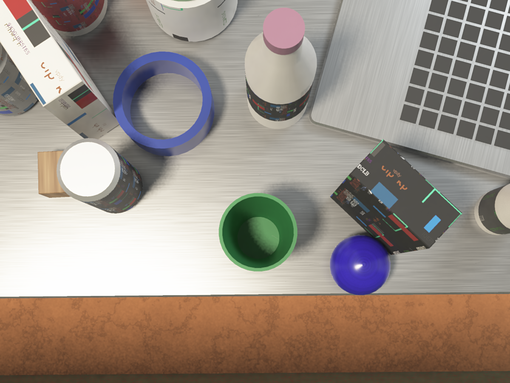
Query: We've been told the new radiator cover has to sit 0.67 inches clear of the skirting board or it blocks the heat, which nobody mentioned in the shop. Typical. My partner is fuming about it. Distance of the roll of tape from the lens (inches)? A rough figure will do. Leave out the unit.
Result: 31
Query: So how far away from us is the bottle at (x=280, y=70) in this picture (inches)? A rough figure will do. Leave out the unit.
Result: 25
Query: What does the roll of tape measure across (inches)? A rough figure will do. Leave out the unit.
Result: 4
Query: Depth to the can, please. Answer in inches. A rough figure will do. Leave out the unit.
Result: 26
